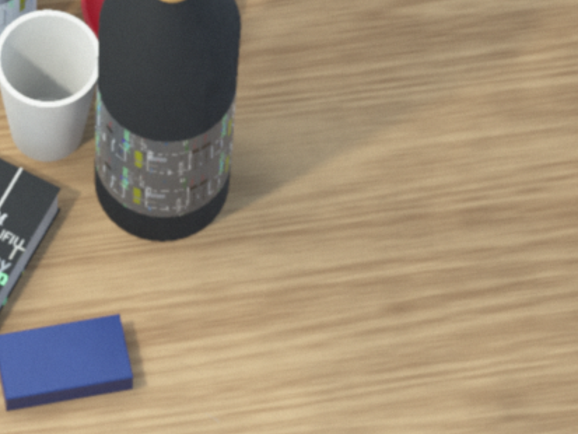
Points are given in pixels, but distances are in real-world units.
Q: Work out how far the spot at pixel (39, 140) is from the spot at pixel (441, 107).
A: 0.9 ft.
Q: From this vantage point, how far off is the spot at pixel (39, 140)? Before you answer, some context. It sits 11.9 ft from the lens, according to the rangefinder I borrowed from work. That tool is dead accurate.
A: 11.9 ft.
